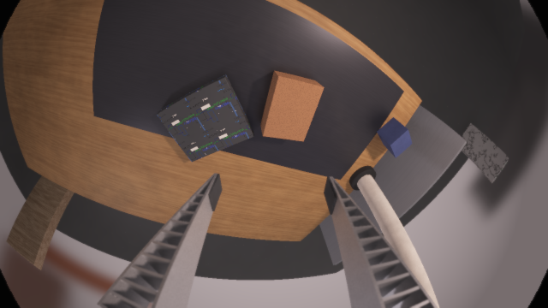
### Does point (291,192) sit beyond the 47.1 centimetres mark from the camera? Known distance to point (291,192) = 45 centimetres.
no

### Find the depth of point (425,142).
42.4 centimetres

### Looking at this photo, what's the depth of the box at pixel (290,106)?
26.7 centimetres

